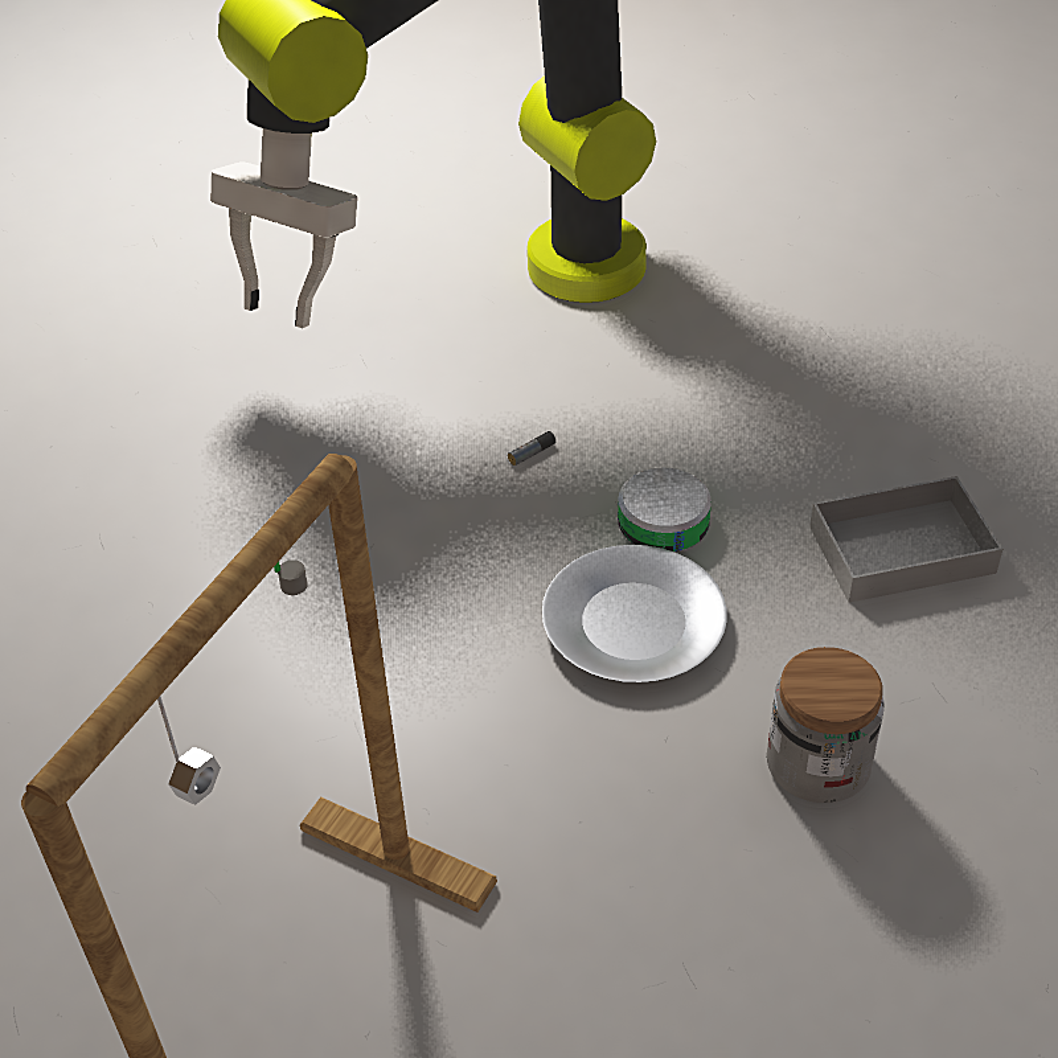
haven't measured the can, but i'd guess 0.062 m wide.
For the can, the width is 0.084 m.
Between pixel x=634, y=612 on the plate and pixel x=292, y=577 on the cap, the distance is 0.544 m.
